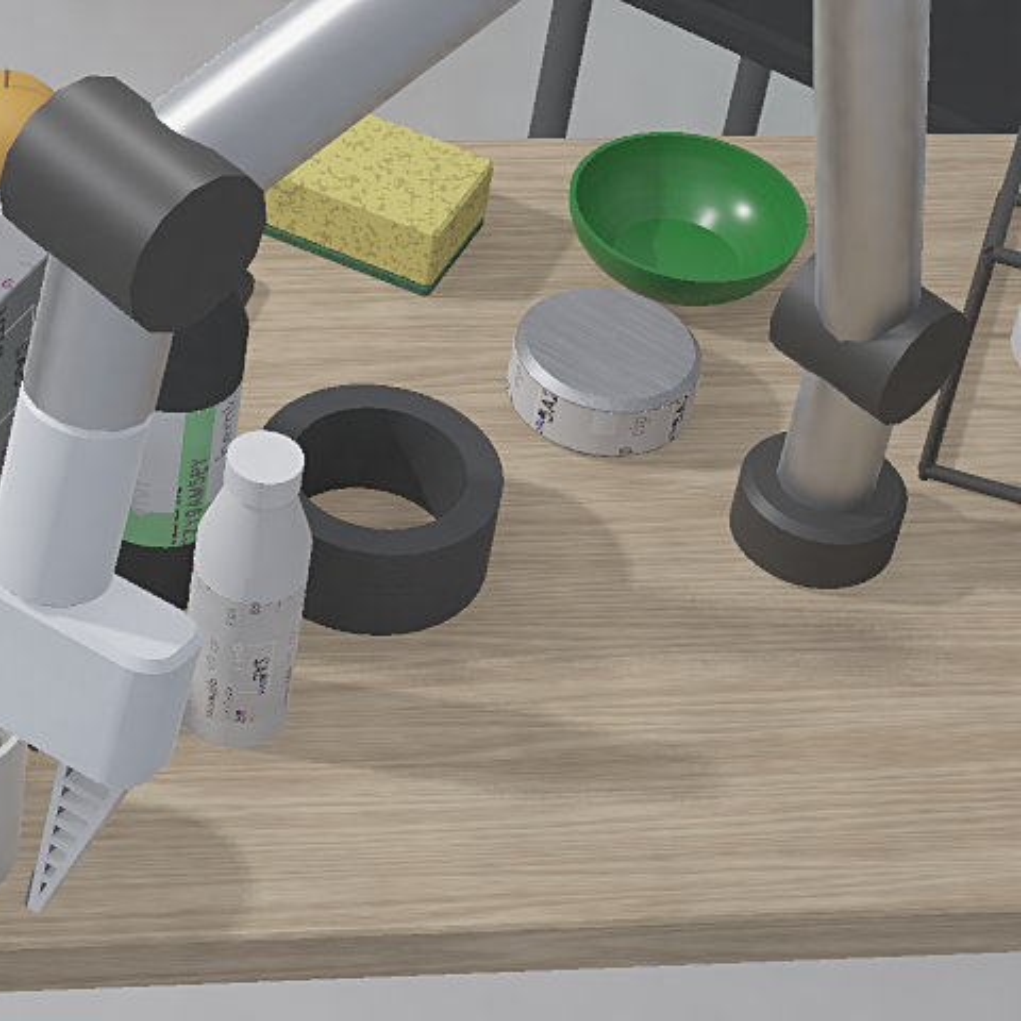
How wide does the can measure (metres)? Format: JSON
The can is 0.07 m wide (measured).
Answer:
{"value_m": 0.07}
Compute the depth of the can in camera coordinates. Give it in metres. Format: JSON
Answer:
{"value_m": 1.32}
